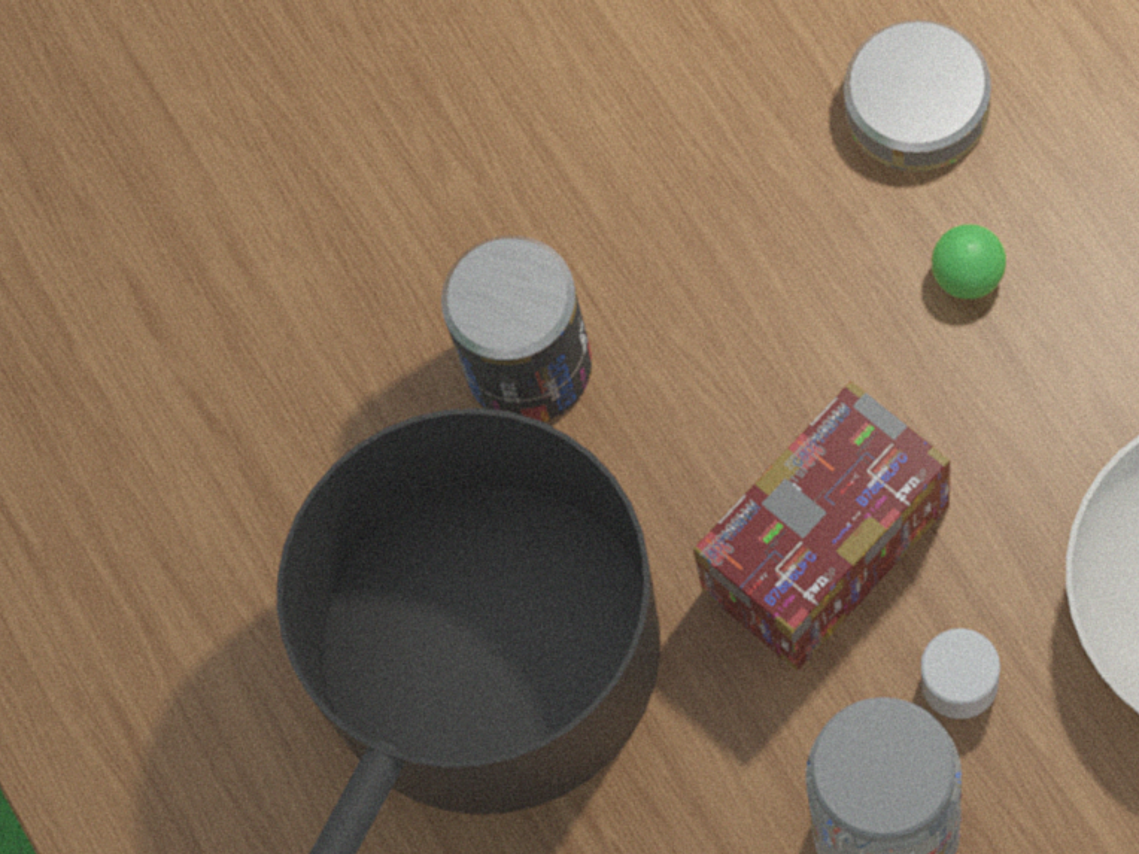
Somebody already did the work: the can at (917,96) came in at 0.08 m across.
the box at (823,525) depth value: 1.73 m
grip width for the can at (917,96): 0.08 m
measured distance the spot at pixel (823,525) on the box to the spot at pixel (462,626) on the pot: 0.21 m
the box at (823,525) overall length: 0.13 m
